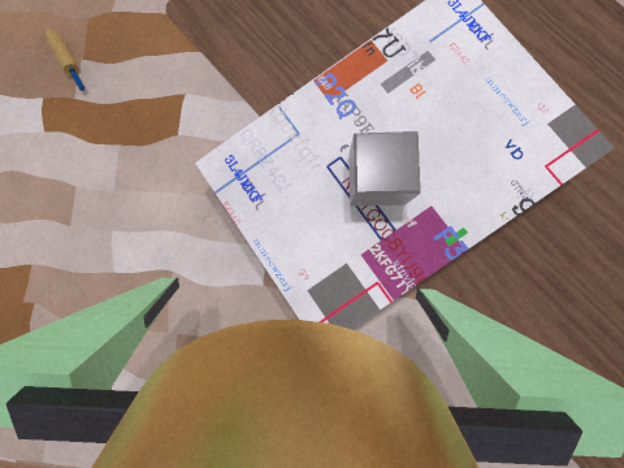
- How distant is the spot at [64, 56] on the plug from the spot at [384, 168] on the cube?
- It's about 24cm.
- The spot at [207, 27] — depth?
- Estimated at 21.5cm.
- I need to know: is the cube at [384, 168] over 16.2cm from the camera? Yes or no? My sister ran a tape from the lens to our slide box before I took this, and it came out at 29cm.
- No.
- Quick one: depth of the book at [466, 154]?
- Roughly 16.6cm from the viewpoint.
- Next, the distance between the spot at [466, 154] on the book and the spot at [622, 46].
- They're about 14cm apart.
